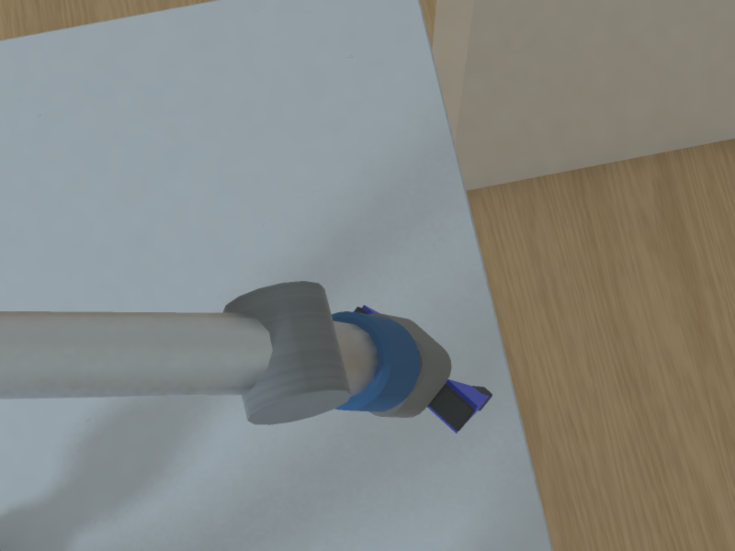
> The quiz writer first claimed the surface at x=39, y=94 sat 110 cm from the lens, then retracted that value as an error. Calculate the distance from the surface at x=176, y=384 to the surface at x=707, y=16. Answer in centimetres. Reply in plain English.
The vector from the surface at x=176, y=384 to the surface at x=707, y=16 has a length of 125 cm.
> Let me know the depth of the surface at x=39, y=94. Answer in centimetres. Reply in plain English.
The camera is separated from the surface at x=39, y=94 by 149 cm.
